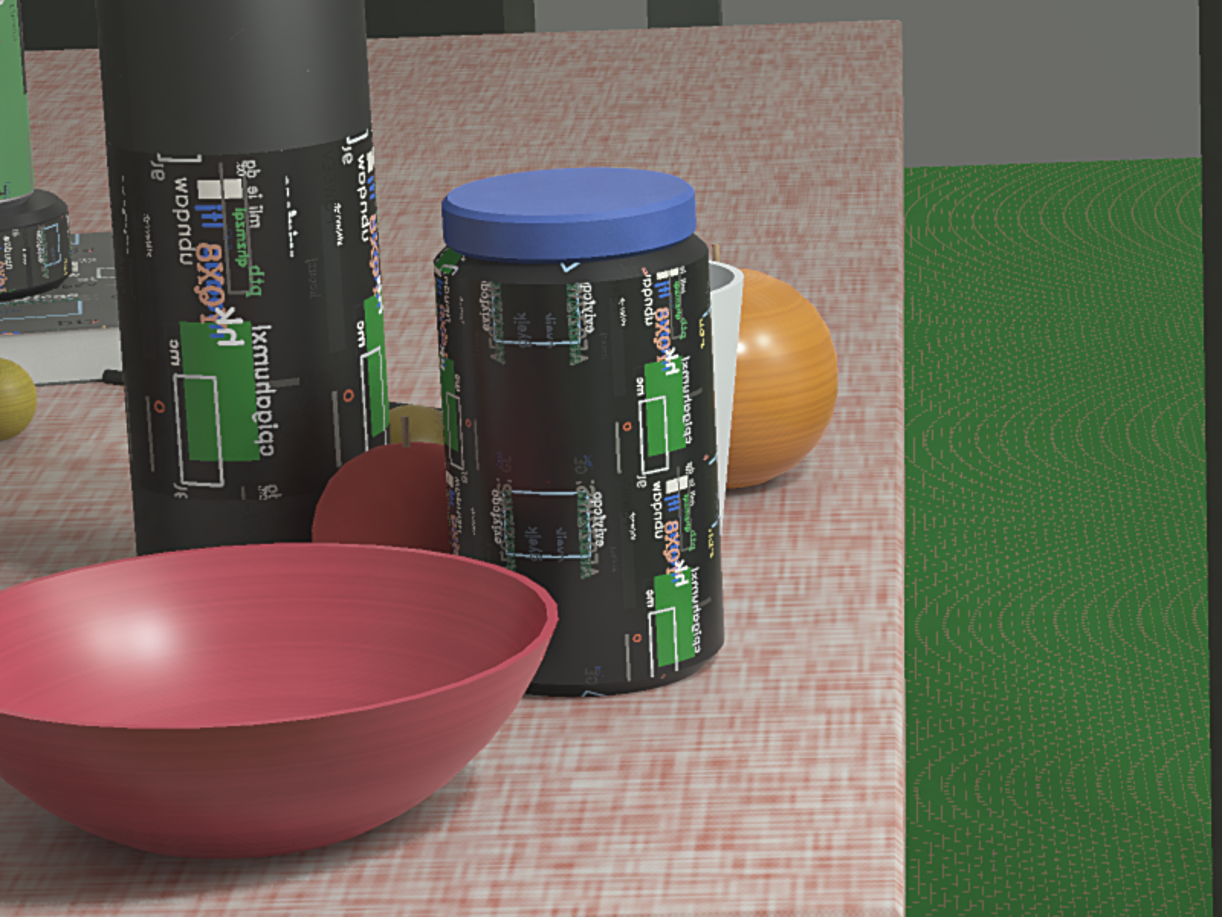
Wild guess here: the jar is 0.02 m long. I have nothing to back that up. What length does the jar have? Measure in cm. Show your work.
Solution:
Depth ≈ 144.8 cm
Opposite edges: (567, 168), (589, 696)
Span in the image = √((589 − 567)² + (696 − 168)²) = 528 px
Focal length ≈ 4680 px
Actual span = depth × span in the image ÷ focal length = 144.8 × 528 ÷ 4680 = 16.3 cm
